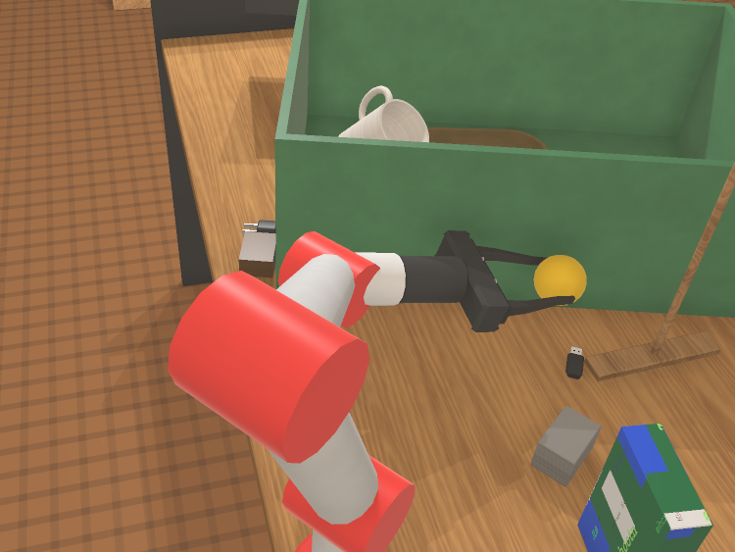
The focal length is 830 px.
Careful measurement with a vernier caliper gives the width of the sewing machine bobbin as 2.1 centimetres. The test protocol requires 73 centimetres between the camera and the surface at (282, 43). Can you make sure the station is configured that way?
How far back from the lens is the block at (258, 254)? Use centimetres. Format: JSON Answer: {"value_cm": 101.1}
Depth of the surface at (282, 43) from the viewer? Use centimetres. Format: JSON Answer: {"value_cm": 145.6}
